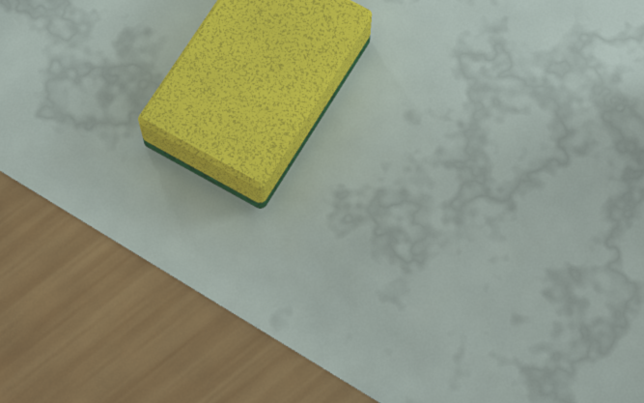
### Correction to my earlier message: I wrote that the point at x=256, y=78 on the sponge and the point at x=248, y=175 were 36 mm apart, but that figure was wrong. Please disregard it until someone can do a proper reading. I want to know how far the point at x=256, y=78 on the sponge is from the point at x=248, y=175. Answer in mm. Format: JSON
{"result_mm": 43}

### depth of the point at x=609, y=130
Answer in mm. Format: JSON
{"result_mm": 656}

